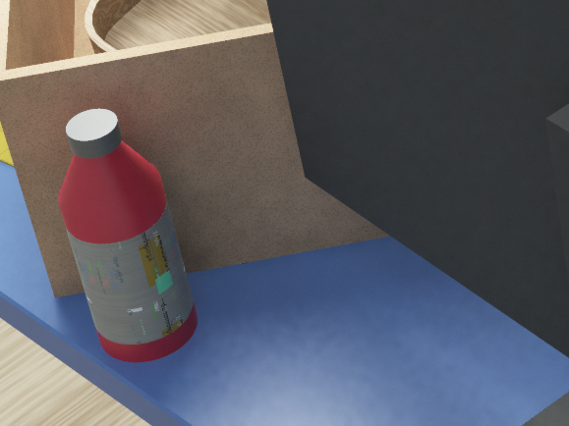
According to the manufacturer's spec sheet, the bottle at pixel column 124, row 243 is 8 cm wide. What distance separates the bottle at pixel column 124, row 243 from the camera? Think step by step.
Actual size ≈ 8.0 cm (your figure)
Opposite edges: (72, 248), (172, 221)
Size in the image = √((172 − 72)² + (248 − 221)²) = 104 px
Focal length ≈ 2330 px
Distance from the camera = focal length × actual size / size in the image = 2330 × 8.0 / 104 = 179.2 cm
